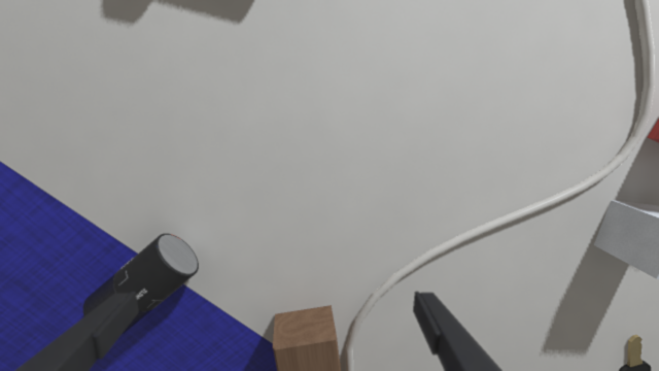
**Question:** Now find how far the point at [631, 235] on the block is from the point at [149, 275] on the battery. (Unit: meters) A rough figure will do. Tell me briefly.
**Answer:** Somewhere around 0.25 meters.

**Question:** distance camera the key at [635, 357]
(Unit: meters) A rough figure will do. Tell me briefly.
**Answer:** Close to 0.24 meters.

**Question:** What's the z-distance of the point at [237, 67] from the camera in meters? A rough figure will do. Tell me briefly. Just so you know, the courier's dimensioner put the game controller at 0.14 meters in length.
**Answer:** The depth is 0.16 meters.

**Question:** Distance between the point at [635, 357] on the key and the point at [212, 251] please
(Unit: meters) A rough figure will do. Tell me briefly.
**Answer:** It comes to 0.29 meters.

